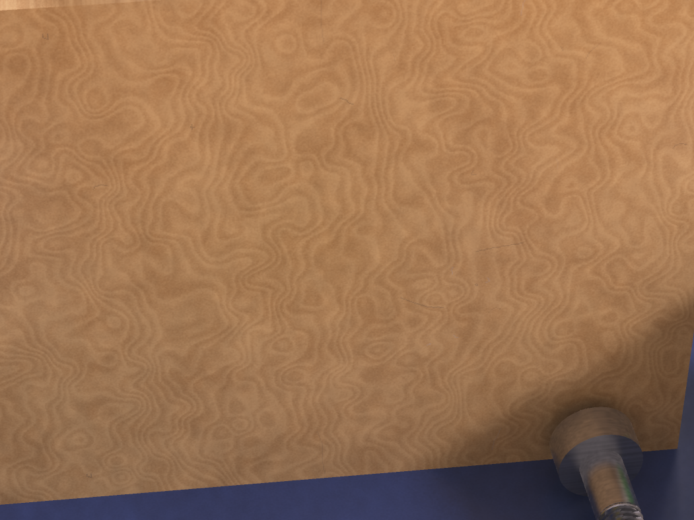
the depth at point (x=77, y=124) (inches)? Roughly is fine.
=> About 27 inches from the camera.
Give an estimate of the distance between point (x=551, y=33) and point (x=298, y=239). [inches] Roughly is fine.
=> Estimated: 4 inches.
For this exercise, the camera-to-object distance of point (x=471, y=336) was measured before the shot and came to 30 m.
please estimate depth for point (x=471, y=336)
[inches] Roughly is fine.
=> That 30 m doesn't fit this picture. I'd estimate 30 inches.
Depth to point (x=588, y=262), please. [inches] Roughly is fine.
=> I'd estimate 29 inches.
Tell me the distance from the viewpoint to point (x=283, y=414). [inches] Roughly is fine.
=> 30 inches or so.
